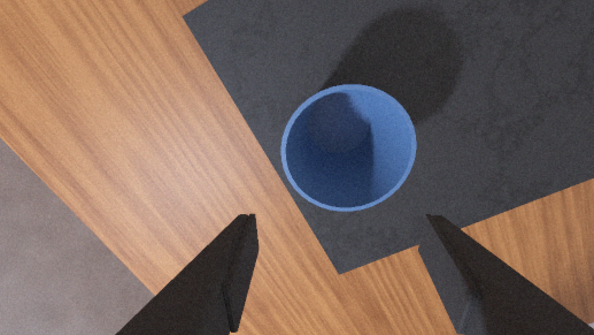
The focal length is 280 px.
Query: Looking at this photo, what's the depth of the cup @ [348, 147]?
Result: 24.8 centimeters
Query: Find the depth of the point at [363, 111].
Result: 23.4 centimeters
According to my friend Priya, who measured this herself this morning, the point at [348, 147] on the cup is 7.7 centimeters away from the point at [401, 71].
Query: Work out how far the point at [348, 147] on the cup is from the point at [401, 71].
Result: 7.7 centimeters
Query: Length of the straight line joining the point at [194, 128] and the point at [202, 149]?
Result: 2 centimeters
